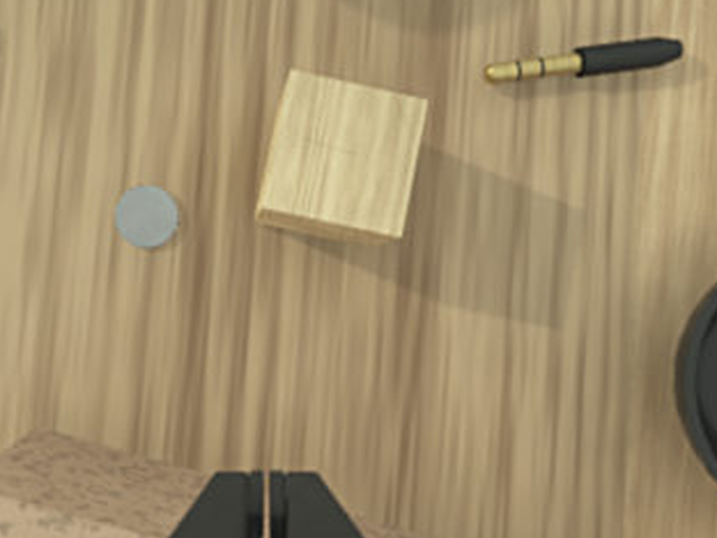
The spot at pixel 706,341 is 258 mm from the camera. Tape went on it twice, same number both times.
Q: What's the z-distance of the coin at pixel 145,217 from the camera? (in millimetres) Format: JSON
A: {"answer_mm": 229}
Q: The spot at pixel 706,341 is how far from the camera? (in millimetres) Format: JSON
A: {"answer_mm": 258}
